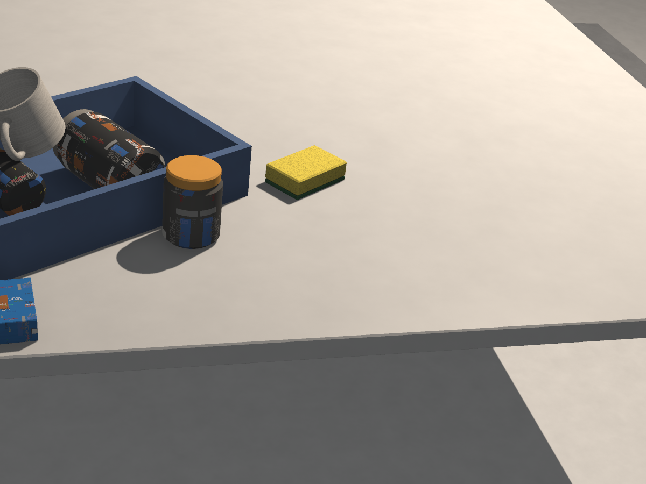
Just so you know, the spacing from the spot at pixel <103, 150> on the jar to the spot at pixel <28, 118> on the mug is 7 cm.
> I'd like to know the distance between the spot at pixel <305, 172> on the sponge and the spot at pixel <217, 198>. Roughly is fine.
14 cm
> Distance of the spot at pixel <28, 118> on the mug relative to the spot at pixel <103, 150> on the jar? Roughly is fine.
It's 7 cm.
